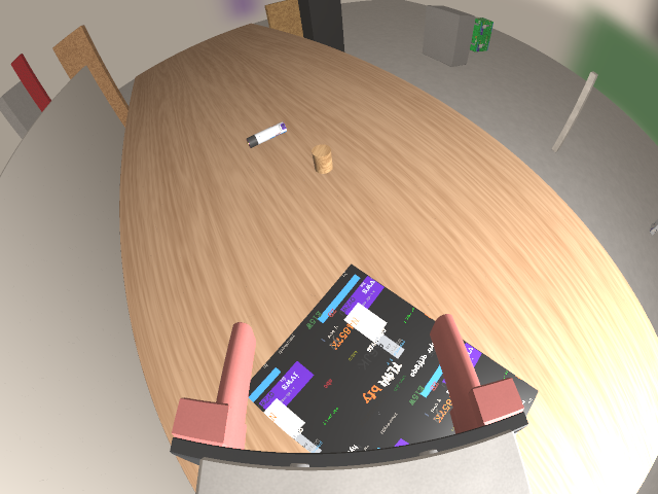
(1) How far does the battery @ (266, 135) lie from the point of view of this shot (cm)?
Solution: It's about 38 cm away.
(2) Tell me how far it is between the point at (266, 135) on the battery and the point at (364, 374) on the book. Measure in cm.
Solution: Somewhere around 36 cm.
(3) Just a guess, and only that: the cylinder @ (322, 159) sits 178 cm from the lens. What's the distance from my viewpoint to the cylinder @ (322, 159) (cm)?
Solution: Approximately 32 cm.
